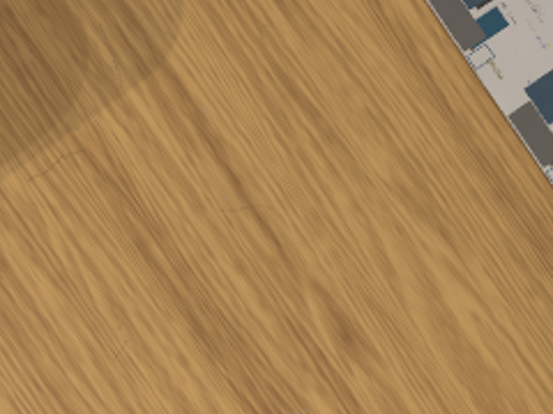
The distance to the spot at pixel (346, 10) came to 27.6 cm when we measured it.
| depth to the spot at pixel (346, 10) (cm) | 27.6 |
